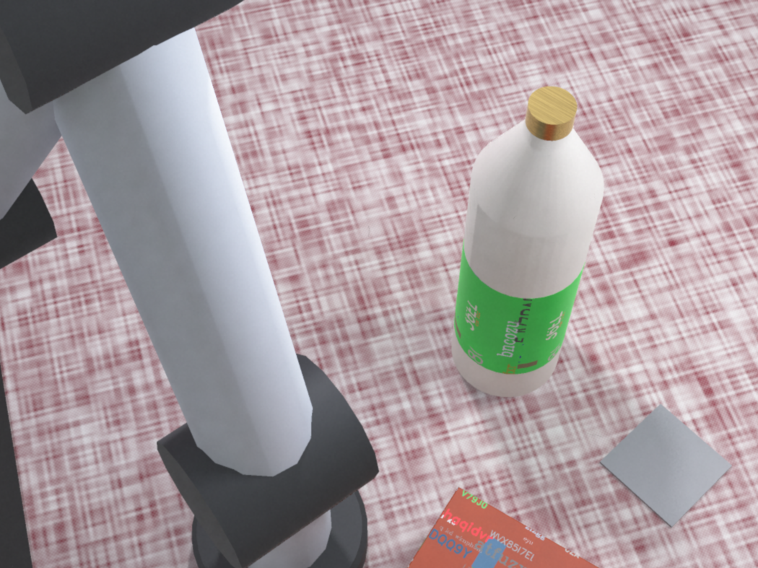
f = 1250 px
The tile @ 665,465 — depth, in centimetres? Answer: Looks like 97 cm.
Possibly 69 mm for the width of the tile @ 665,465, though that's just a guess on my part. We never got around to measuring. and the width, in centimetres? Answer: Just about 7.2 cm.
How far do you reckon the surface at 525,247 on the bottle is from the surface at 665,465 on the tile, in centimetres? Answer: My estimate is 25.9 cm.
